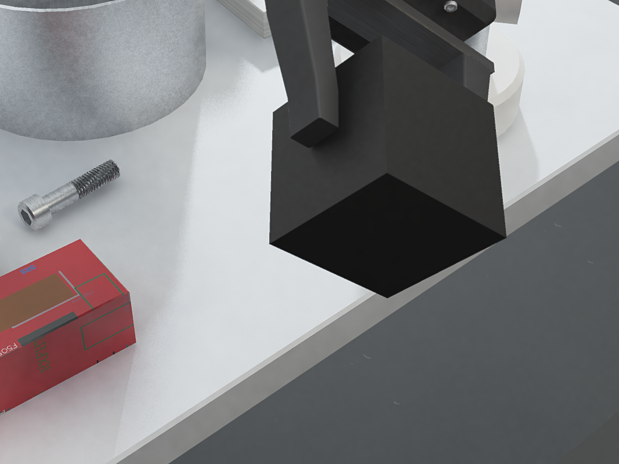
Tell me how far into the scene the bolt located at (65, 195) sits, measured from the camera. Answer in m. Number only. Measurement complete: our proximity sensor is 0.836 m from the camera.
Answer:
0.664
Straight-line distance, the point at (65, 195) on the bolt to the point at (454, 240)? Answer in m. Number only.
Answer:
0.328
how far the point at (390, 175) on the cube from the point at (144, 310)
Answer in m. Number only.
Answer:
0.284
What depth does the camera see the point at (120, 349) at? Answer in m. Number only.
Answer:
0.596
